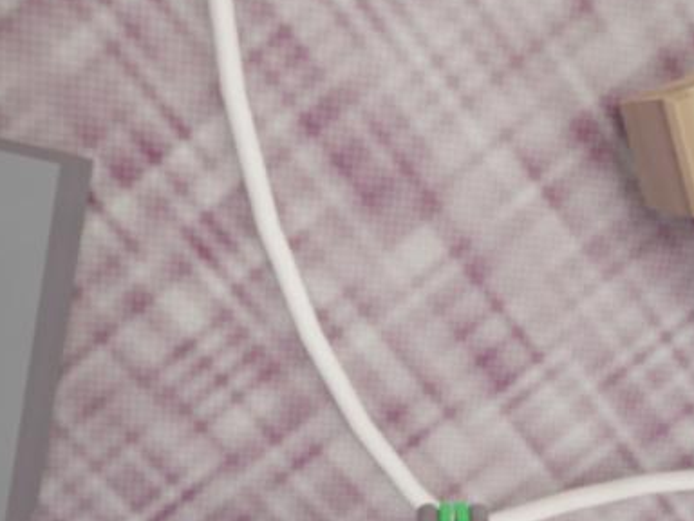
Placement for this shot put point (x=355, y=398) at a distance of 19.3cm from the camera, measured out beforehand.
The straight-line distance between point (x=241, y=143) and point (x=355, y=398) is 6.5cm.
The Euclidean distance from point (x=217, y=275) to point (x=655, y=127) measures 10.3cm.
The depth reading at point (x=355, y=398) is 19.3cm.
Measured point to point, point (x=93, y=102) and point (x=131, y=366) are 6cm apart.
